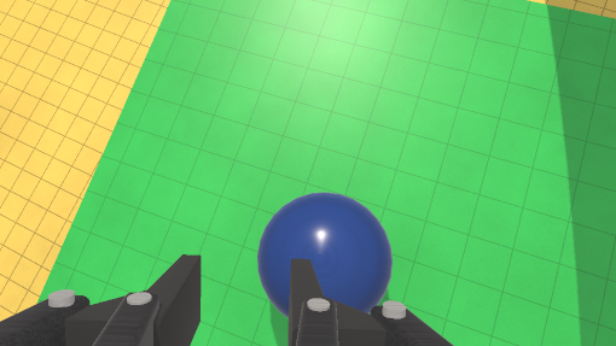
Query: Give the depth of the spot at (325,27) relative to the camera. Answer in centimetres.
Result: 22.8
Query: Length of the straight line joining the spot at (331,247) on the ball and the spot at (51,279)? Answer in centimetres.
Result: 16.1
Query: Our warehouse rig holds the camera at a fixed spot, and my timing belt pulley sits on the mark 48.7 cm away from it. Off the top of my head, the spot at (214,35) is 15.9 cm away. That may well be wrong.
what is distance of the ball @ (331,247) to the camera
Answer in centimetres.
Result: 14.7
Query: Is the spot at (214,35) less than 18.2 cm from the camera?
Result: No
